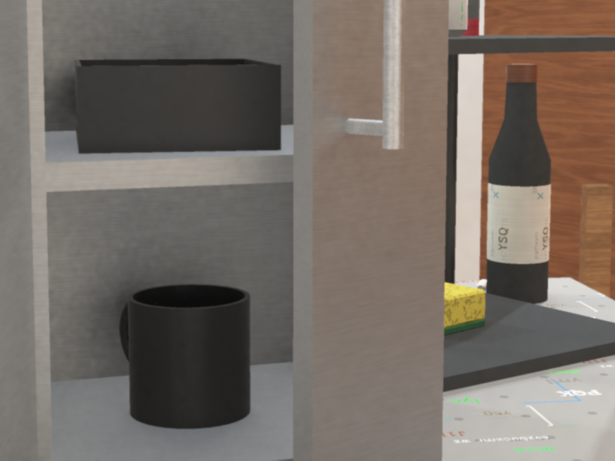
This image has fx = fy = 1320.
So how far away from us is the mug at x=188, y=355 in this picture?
83 cm
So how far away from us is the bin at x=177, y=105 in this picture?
76.9 cm
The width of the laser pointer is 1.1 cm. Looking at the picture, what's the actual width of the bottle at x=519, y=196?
5.9 cm
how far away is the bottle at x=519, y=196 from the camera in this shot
126.5 cm
